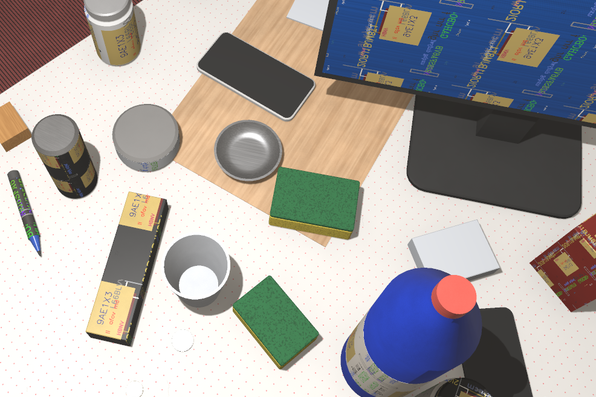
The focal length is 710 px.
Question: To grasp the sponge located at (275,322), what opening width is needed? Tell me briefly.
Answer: The sponge located at (275,322) measures 6 cm across.

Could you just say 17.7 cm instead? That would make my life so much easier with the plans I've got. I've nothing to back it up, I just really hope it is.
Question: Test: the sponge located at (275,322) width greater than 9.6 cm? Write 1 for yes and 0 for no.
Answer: 0

